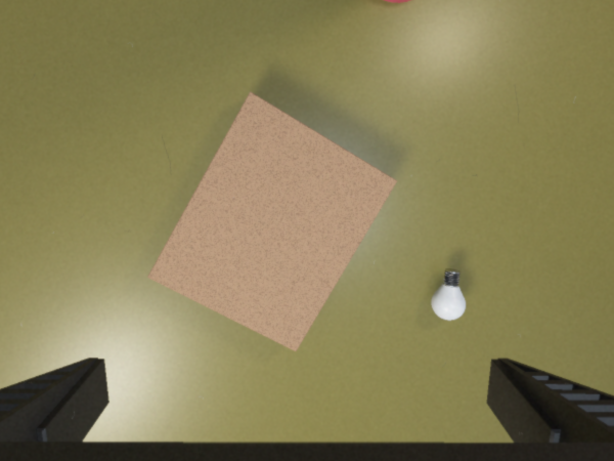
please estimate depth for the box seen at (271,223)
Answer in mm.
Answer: approx. 391 mm
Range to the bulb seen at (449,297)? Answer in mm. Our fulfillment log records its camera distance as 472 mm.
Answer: 472 mm
